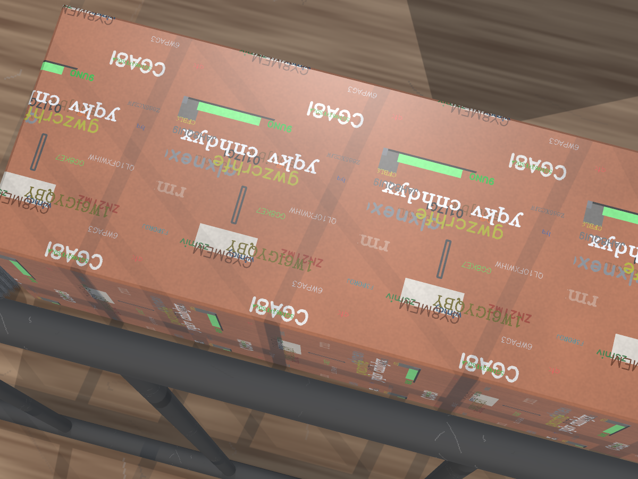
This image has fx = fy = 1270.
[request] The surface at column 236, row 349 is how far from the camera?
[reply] It's roughly 15 in from the lens.
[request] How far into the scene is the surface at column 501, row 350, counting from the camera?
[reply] It's 12.6 in away.
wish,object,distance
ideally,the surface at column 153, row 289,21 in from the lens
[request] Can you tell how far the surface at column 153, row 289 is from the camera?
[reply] Roughly 12.8 in.
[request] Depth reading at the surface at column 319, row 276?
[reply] Estimated at 12.8 in.
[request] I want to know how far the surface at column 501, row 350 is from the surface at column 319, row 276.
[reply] About 2 in, straight-line.
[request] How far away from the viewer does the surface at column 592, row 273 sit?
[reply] The surface at column 592, row 273 sits about 12.8 in away.
